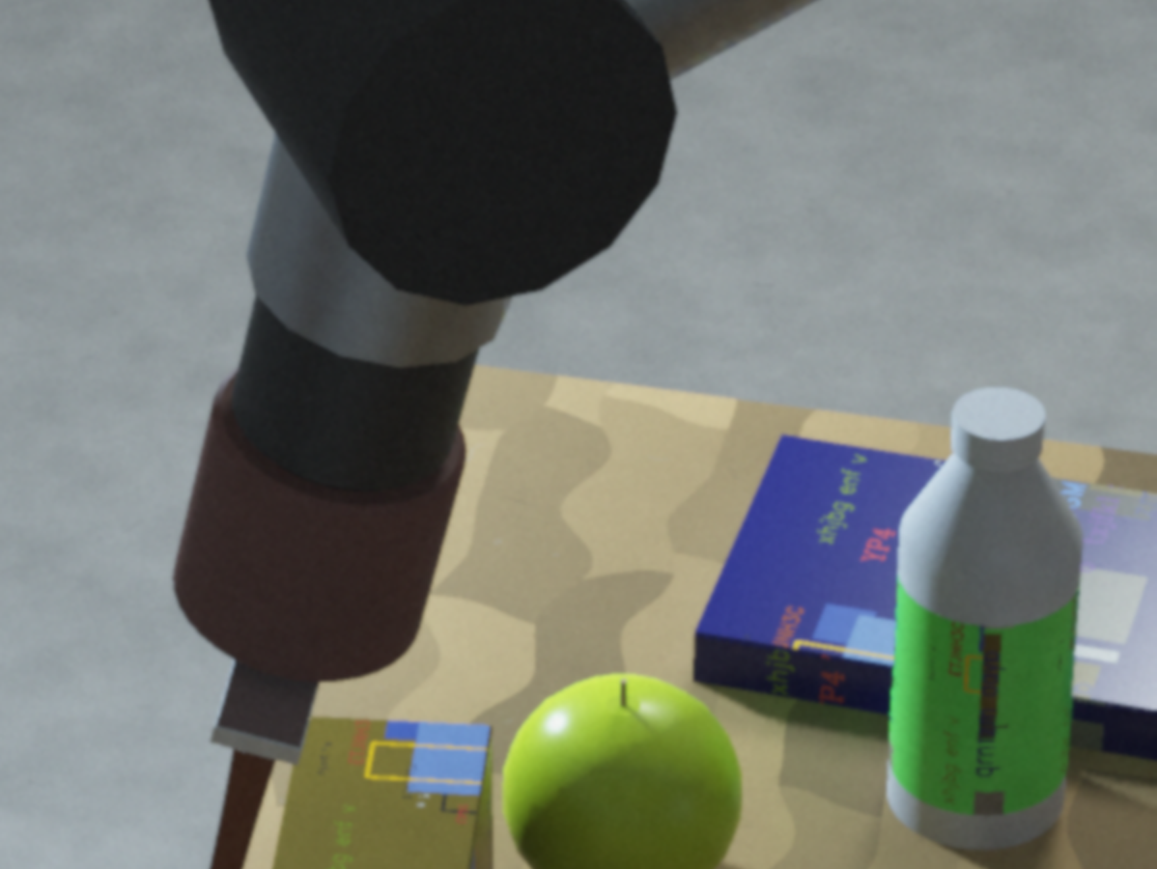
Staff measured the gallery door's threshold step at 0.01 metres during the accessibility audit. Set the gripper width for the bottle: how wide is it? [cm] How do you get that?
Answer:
Distance from the camera ≈ 185.1 cm
Endpoints: (897, 613), (1077, 624)
Apparent span = √((1077 − 897)² + (624 − 613)²) = 180 px
Focal length ≈ 5540 px
Actual span = distance from the camera × apparent span ÷ focal length = 185.1 × 180 ÷ 5540 = 6.0 cm
